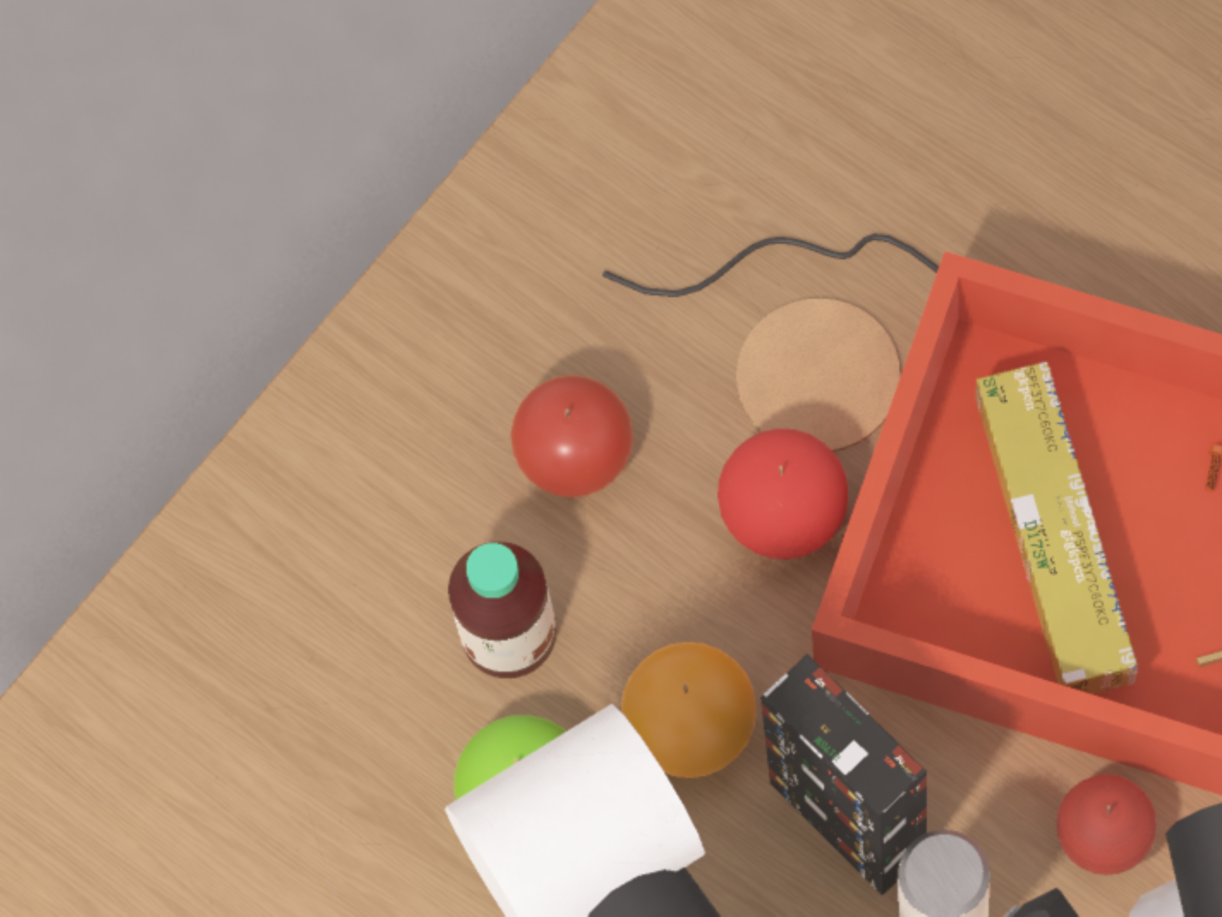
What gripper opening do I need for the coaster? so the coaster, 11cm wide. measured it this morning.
11cm

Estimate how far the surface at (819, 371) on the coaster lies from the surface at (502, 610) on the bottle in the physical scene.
31cm

